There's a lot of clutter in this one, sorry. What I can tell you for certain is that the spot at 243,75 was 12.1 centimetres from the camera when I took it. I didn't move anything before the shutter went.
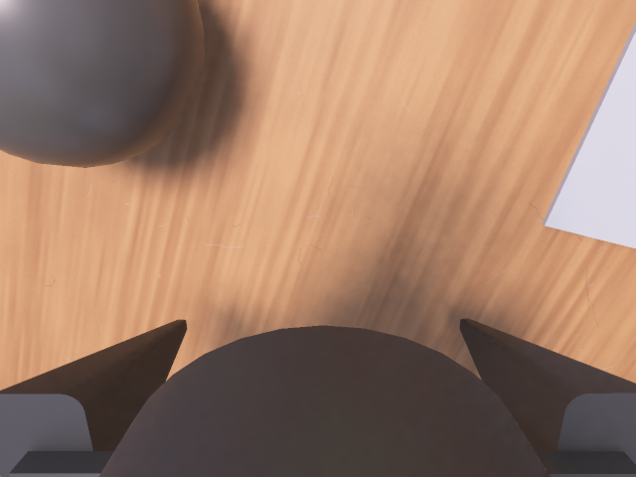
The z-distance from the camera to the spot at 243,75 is 12.1 centimetres.
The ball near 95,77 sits 7.3 centimetres from the camera.
